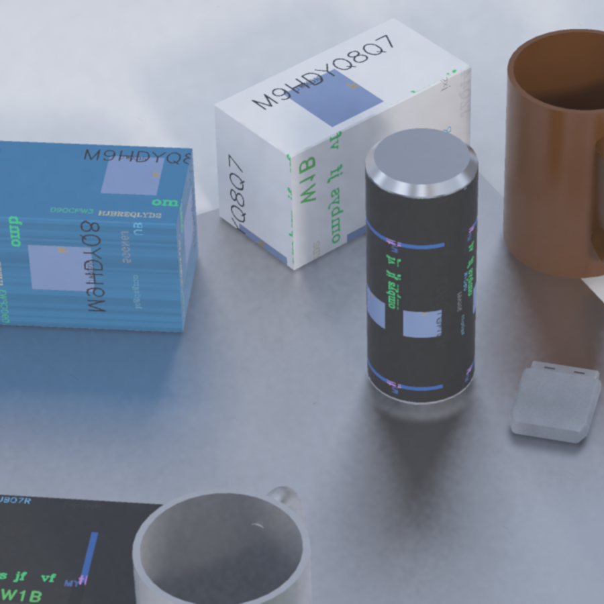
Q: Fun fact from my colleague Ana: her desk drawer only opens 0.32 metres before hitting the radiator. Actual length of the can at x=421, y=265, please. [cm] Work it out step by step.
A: Depth ~ 141.2 cm
Opposite edges: (421, 128), (421, 404)
Size in the image = 404 - 128 = 276 px
Focal length ~ 2950 px
Actual size = depth * size in the image / focal length = 141.2 * 276 / 2950 = 13.2 cm
